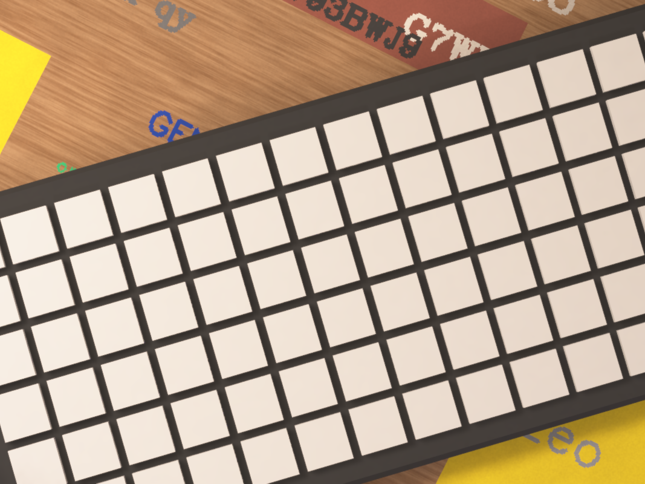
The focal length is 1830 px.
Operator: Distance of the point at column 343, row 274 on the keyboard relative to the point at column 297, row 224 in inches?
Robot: 0.9 in
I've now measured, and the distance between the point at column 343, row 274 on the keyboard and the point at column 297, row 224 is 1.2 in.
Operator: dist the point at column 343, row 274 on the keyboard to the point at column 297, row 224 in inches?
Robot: 1.2 in
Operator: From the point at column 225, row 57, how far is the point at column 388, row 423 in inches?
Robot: 7.3 in
